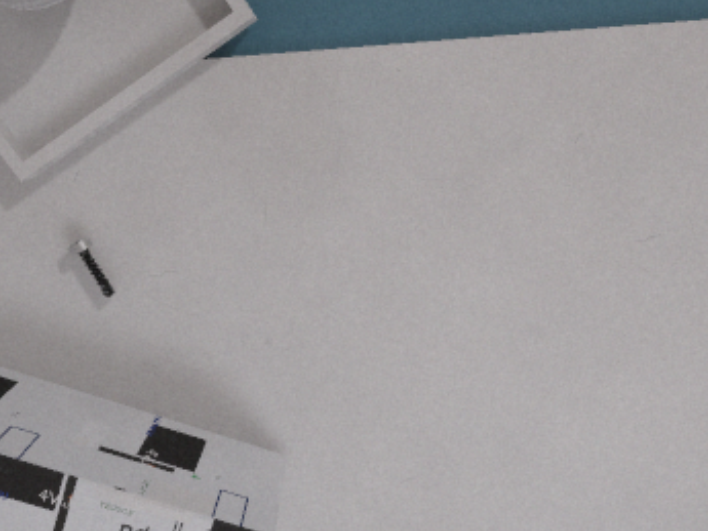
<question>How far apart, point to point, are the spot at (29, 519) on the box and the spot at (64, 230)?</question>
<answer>About 9 centimeters, straight-line.</answer>
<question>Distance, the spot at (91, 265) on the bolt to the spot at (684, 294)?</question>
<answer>Somewhere around 19.5 centimeters.</answer>
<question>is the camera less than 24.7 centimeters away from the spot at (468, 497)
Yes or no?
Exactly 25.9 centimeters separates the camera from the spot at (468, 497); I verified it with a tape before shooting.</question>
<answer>No</answer>
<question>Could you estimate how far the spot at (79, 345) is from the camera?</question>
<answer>The camera is 24.4 centimeters from the spot at (79, 345).</answer>
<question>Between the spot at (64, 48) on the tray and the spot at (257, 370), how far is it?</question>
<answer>It comes to 11.8 centimeters.</answer>
